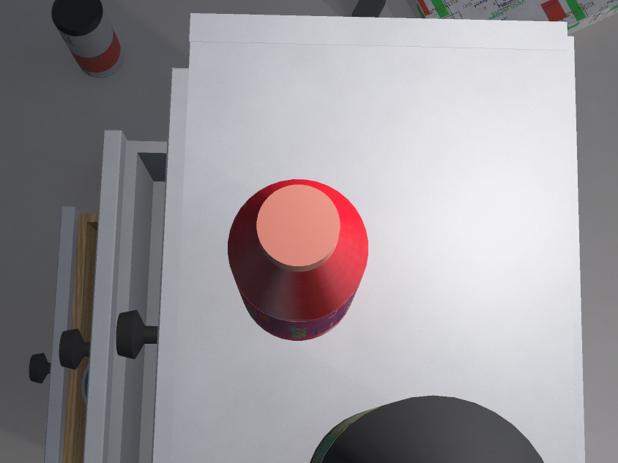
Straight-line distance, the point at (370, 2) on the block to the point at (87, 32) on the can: 321 millimeters.
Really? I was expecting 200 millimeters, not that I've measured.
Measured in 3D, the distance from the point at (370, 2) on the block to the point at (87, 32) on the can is 321 millimeters.
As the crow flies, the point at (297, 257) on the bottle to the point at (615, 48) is 926 millimeters.
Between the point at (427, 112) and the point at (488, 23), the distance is 59 millimeters.
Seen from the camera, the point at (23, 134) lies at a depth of 1162 millimeters.
